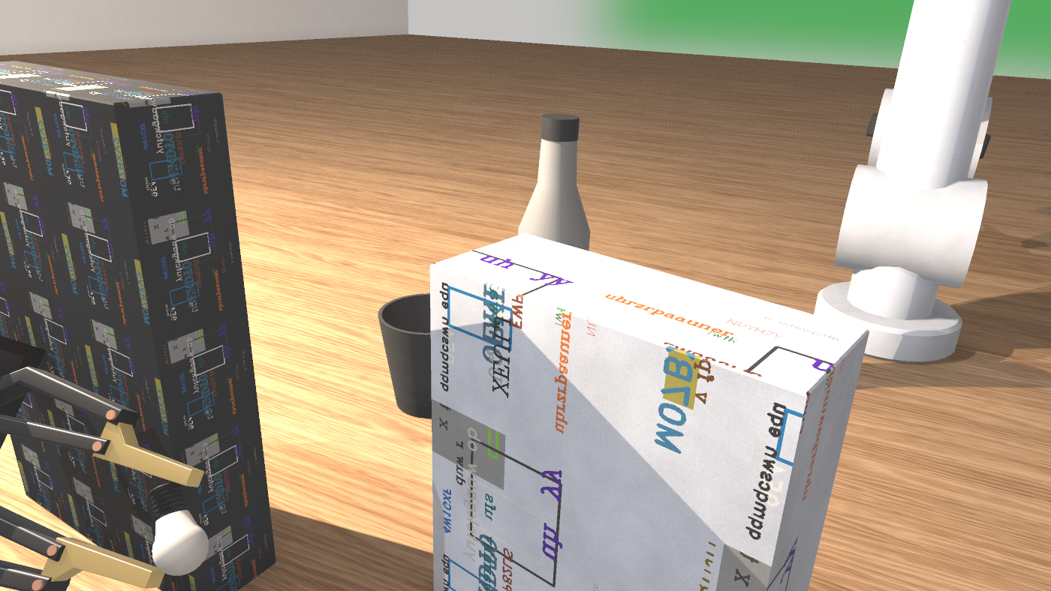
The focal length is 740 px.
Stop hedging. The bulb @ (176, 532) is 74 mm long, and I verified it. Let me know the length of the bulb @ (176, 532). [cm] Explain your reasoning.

Real size ≈ 7.4 cm (from the question)
There's nothing to calculate: the length is 7.4 cm.
